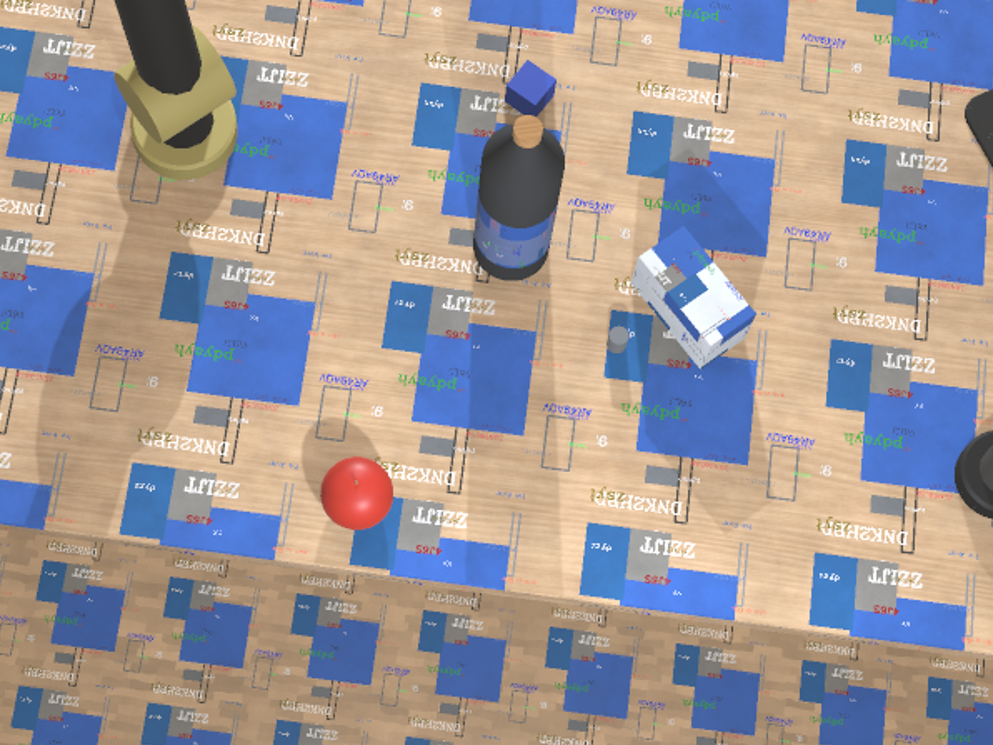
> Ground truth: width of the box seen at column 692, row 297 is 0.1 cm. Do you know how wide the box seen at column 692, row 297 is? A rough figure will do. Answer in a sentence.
Roughly 0.1 meters. The 0.1 cm figure must have the wrong number or unit.
